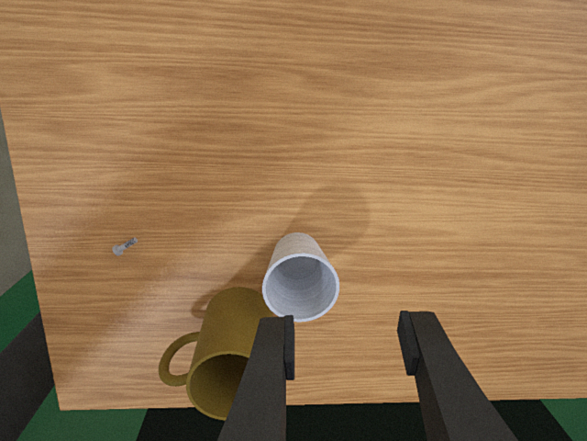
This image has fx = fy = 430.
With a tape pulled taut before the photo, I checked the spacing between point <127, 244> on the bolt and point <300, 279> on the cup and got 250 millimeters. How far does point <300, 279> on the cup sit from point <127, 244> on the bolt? 250 millimeters, going by the figure you gave.
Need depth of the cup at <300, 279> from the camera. That's 626 millimeters.
